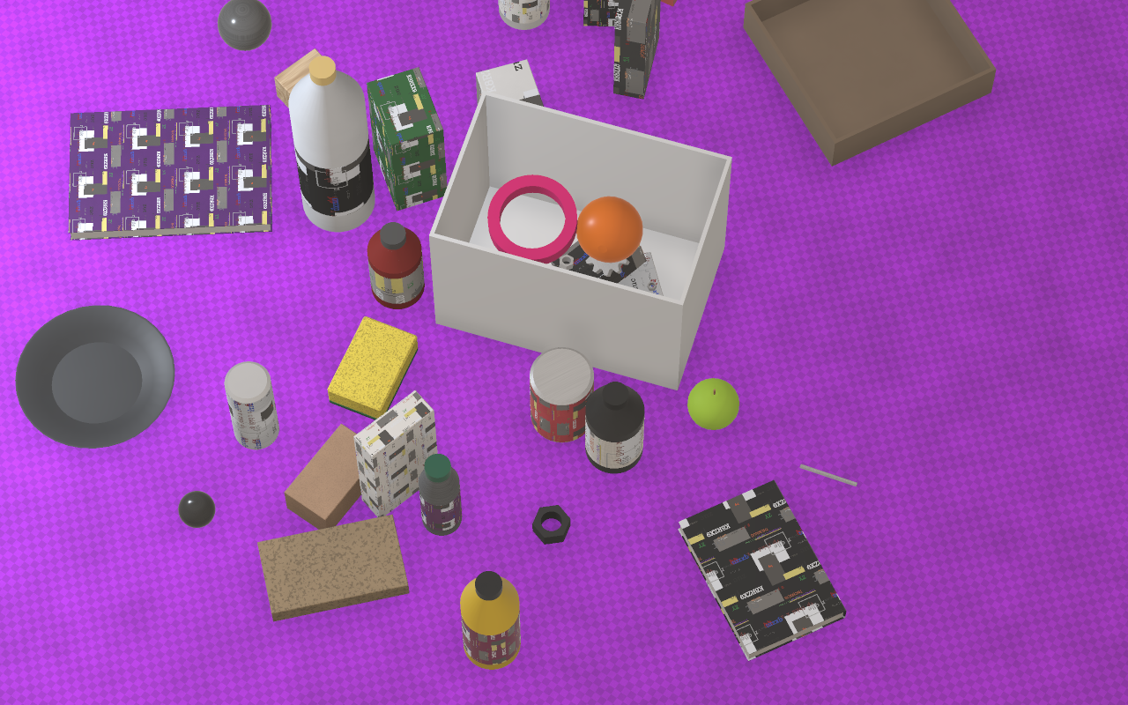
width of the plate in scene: 19 centimetres
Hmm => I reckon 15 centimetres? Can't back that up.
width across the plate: 19 centimetres
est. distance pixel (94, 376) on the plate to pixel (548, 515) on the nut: 57 centimetres
